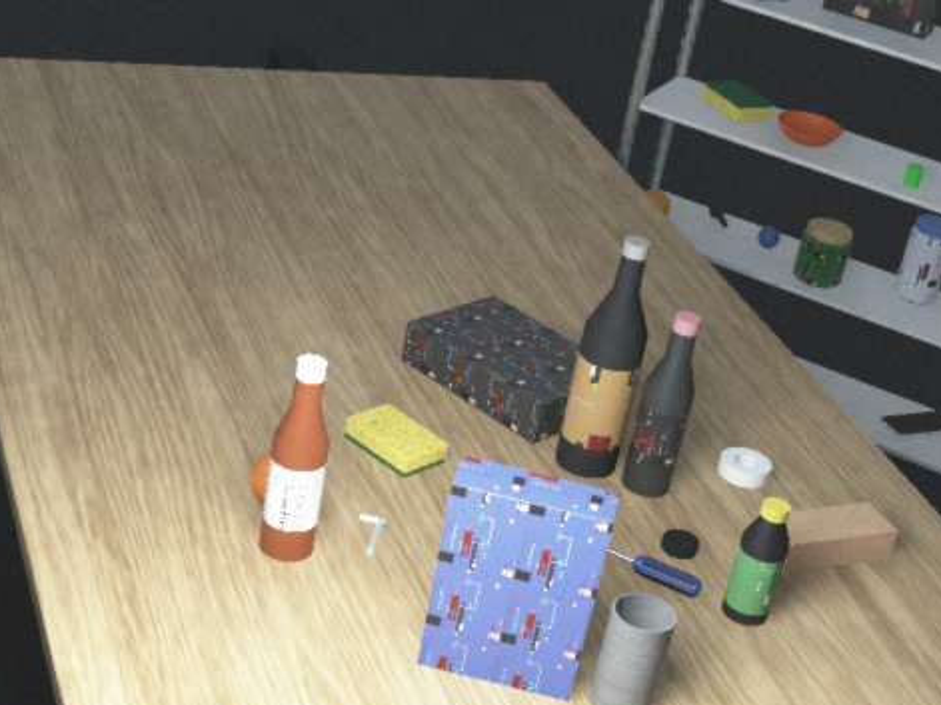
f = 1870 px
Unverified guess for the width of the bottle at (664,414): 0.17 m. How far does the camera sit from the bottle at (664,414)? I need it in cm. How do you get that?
Physical size ≈ 5.9 cm
Opposite edges: (641, 398), (689, 410)
Apparent size = √((689 - 641)² + (410 - 398)²) = 49 px
Depth = focal length × physical size / apparent size = 1870 × 5.9 / 49 = 225.2 cm
